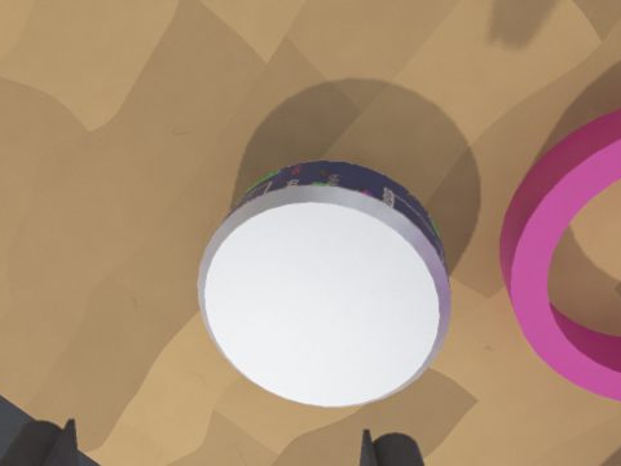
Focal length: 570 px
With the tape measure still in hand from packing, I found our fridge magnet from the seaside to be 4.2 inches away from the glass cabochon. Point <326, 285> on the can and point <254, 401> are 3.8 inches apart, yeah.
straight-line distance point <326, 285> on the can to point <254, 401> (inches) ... 3.8
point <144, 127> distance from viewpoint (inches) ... 8.2
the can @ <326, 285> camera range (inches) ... 7.2
